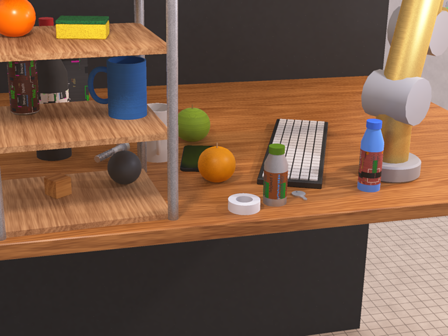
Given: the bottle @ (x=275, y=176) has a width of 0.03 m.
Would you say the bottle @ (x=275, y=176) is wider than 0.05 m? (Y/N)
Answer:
N
